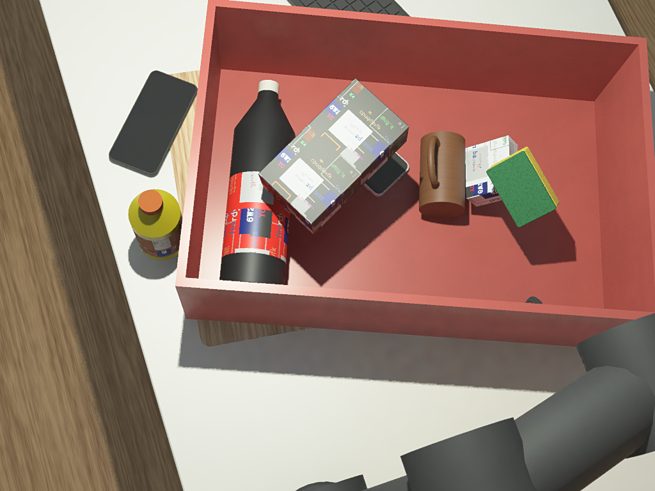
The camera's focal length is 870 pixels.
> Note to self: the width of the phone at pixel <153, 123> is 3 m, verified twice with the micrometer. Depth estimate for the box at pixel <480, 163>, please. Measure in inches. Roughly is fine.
49in.
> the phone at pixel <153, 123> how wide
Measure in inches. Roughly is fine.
3 m can't be right. It looks like about 3in.
